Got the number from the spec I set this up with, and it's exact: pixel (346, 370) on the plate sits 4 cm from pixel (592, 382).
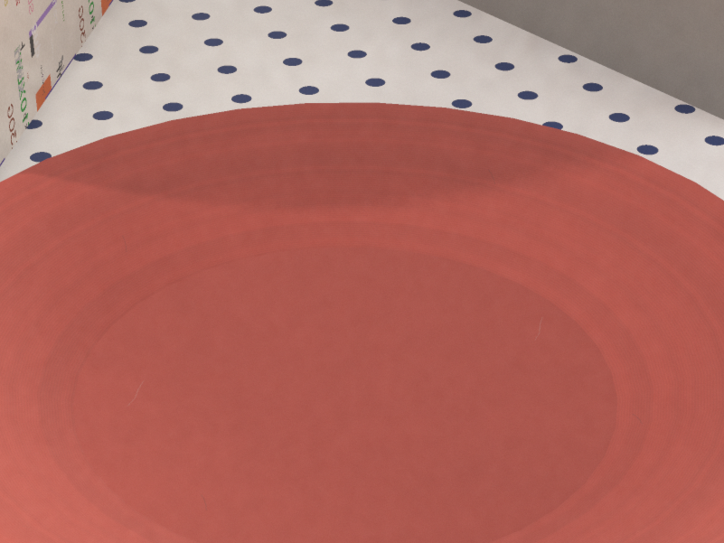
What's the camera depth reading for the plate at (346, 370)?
29.1 cm

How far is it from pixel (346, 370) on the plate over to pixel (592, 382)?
4 cm

